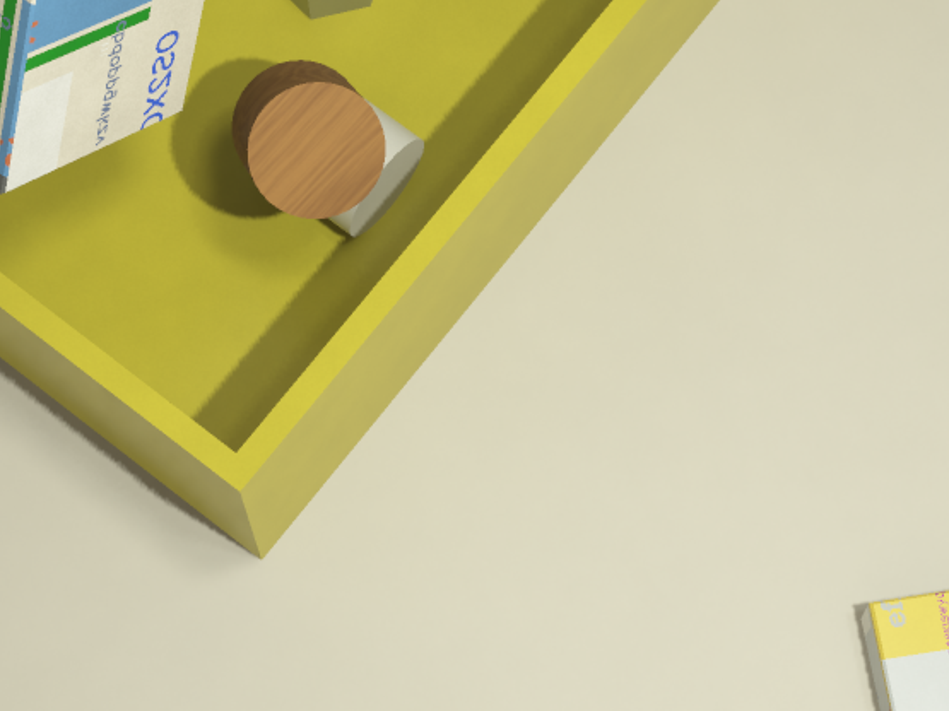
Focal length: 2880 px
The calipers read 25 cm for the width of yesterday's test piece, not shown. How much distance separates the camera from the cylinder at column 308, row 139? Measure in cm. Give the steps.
Real span: about 4.5 cm
Edge pixels: (253, 81), (362, 200)
Apparent span = sqrt((362 - 253)^2 + (200 - 81)^2) = 161 px
Distance from the camera = focal length * real span / apparent span = 2880 * 4.5 / 161 = 80.5 cm
